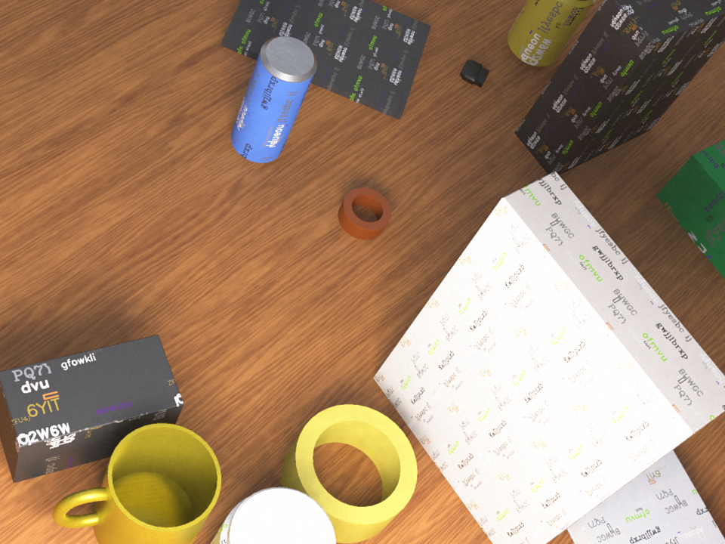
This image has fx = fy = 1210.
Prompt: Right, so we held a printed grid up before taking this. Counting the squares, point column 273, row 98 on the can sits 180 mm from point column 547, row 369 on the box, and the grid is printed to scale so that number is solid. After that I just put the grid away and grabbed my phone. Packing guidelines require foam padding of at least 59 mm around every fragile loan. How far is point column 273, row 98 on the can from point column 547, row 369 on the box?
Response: 180 mm

